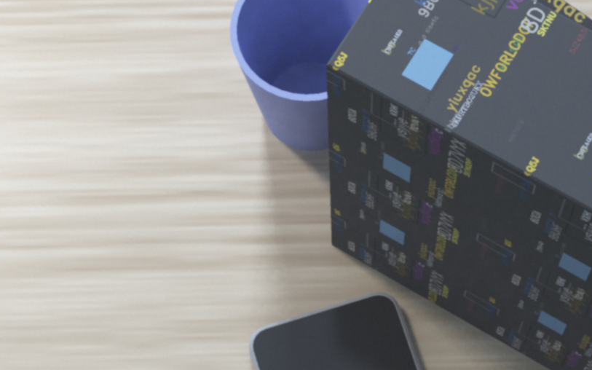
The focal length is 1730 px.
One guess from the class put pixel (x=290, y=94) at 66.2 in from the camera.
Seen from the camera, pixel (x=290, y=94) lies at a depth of 29.9 in.
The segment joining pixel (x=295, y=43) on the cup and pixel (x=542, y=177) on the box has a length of 9.9 in.
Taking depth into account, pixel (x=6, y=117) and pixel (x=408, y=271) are 8.5 in apart.
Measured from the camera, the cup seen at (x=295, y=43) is 32.9 in away.
